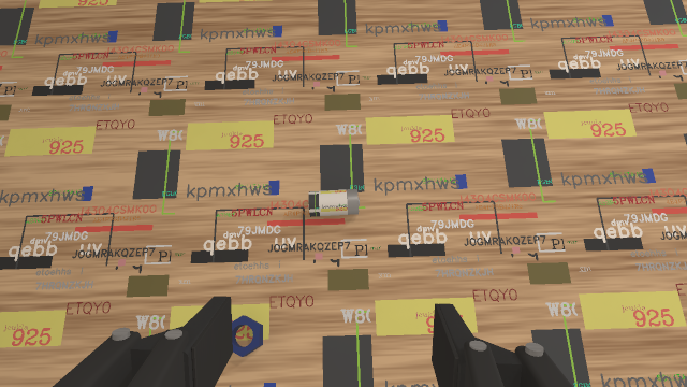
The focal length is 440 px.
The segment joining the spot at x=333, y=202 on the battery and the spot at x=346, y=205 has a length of 0.013 m.
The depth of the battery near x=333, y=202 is 0.437 m.
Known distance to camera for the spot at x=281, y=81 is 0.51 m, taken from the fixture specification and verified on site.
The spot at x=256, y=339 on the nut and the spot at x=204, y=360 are 0.292 m apart.
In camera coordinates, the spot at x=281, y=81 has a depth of 0.51 m.
